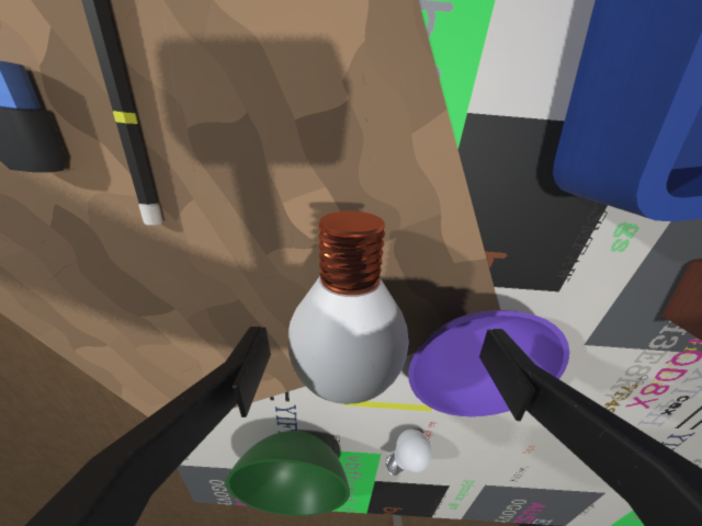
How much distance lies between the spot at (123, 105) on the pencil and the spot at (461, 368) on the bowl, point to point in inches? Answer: 8.6 inches
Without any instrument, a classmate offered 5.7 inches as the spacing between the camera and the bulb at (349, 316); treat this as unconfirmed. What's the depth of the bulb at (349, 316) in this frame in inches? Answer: 3.8 inches
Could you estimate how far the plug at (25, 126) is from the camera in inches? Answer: 3.8 inches
